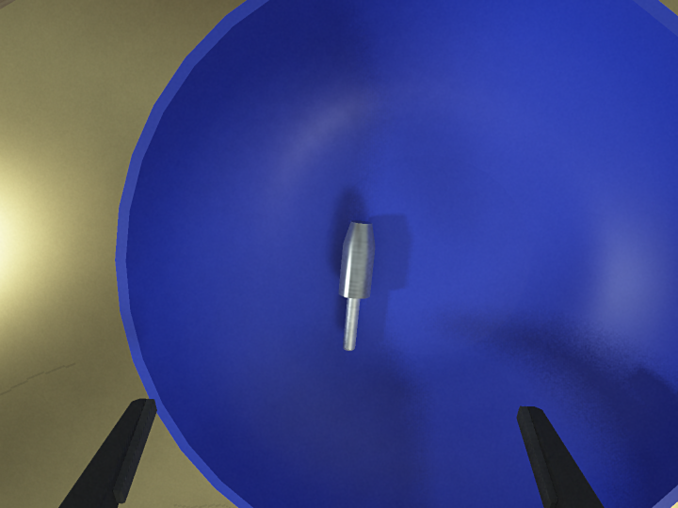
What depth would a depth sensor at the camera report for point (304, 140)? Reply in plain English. I'd say 0.174 m.
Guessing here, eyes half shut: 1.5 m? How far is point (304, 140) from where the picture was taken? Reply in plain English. 0.174 m or so.
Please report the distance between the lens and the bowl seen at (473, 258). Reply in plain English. Roughly 0.178 m from the viewpoint.
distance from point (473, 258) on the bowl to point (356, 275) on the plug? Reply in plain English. roughly 0.036 m
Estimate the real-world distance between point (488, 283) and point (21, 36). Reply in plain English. Close to 0.172 m.
